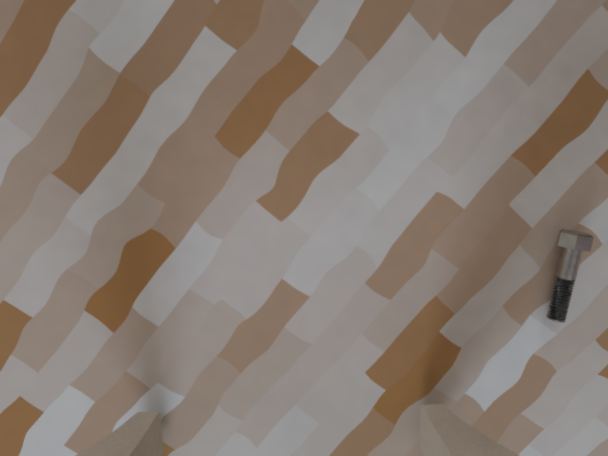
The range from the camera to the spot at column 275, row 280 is 0.125m.
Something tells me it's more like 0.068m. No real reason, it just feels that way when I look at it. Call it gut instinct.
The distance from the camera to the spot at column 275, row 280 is 0.125m.
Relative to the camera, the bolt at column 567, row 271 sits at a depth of 0.121m.
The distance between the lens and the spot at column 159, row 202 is 0.12m.
